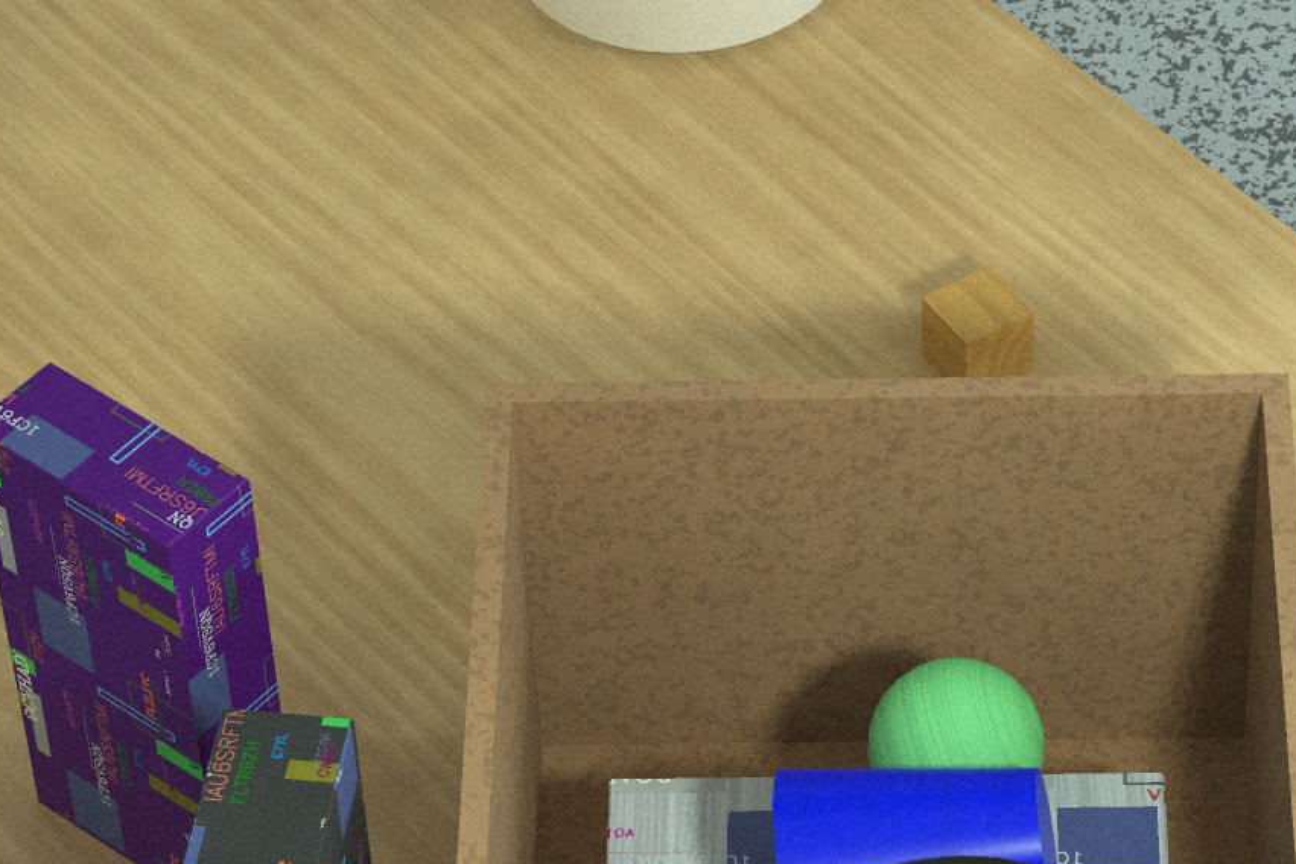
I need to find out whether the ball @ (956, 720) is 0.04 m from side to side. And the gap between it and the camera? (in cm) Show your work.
Physical size ≈ 5.2 cm
Edge pixels: (875, 712), (1038, 713)
Size in pixels = sqrt((1038 - 875)^2 + (713 - 712)^2) = 163 px
Focal length ≈ 5630 px
Distance = focal length * physical size / size in pixels = 5630 * 5.2 / 163 = 179.6 cm
